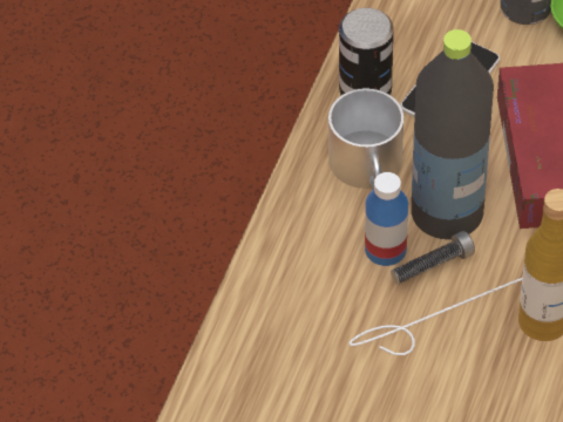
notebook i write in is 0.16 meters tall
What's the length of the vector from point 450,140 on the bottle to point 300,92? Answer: Close to 1.48 meters.
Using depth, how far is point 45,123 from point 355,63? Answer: Looks like 1.32 meters.
